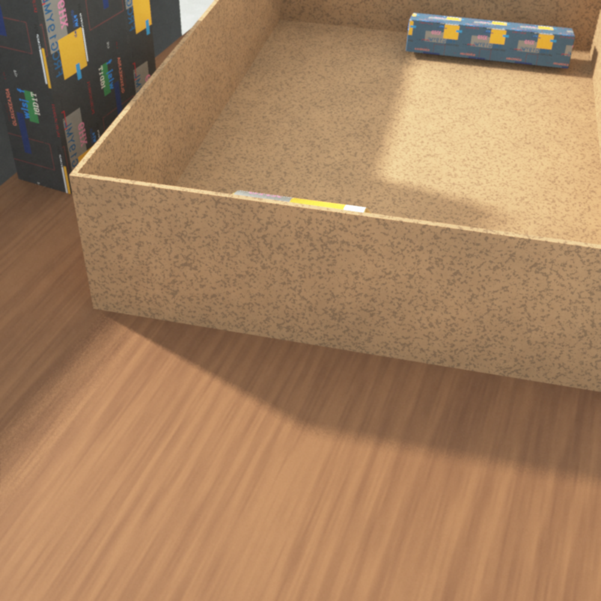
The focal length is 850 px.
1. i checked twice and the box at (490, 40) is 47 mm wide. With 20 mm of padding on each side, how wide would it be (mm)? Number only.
87
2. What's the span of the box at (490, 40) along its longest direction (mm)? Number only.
188
